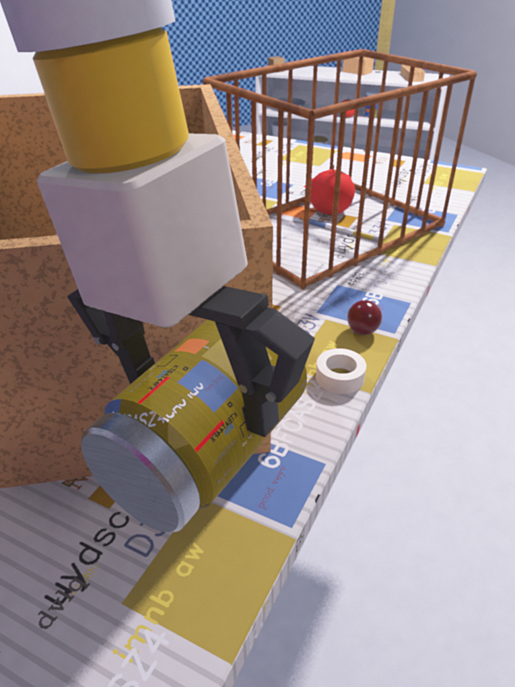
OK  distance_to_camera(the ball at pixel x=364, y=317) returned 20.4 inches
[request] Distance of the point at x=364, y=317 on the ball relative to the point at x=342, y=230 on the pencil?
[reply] The point at x=342, y=230 on the pencil and the point at x=364, y=317 on the ball are 8.9 inches apart.
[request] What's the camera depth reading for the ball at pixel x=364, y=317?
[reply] The ball at pixel x=364, y=317 sits 20.4 inches from the camera.
